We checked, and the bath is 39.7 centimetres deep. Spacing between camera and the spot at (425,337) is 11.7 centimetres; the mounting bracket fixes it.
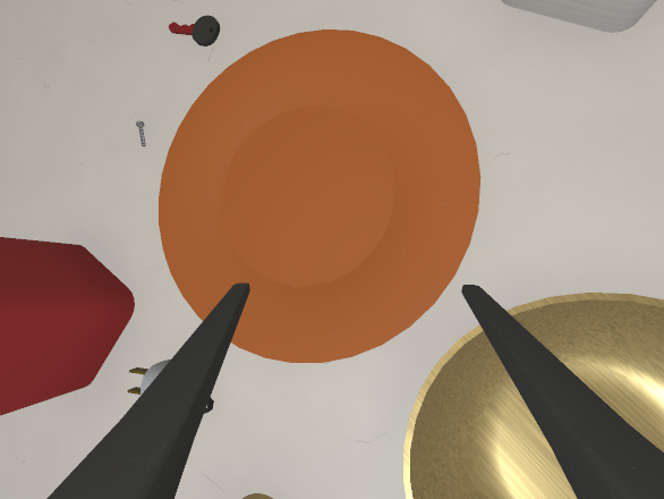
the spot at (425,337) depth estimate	11.7 centimetres
